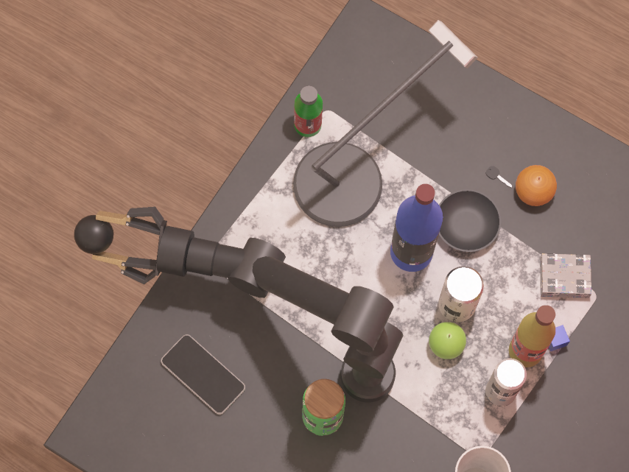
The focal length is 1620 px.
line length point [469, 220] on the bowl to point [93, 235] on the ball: 0.7 metres
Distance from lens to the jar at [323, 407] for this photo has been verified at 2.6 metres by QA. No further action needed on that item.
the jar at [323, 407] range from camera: 2.6 metres
